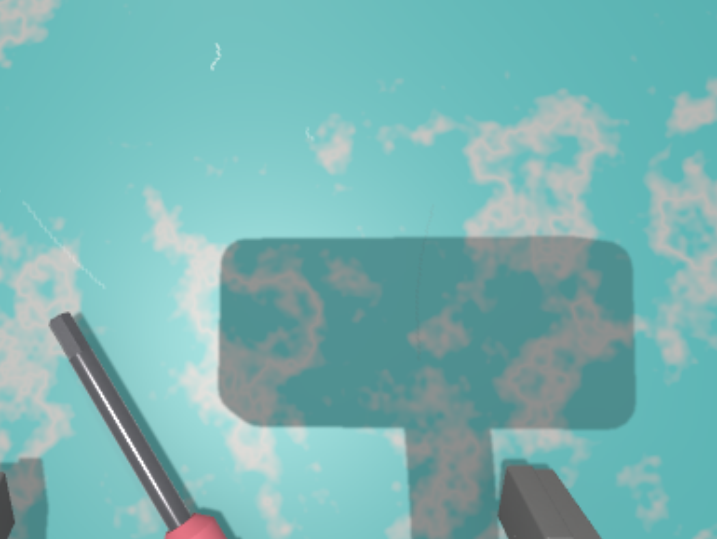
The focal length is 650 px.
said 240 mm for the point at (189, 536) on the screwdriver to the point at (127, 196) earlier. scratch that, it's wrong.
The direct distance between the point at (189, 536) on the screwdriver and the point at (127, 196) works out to 80 mm.
